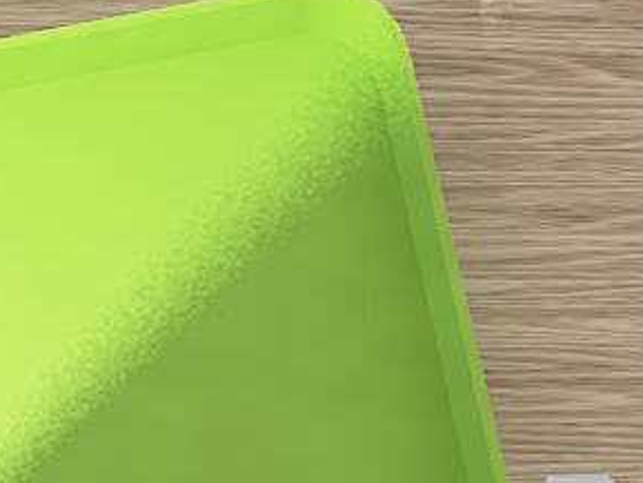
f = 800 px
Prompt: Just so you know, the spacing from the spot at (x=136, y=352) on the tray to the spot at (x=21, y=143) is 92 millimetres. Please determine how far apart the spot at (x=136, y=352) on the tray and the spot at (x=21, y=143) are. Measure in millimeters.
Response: 92 millimetres

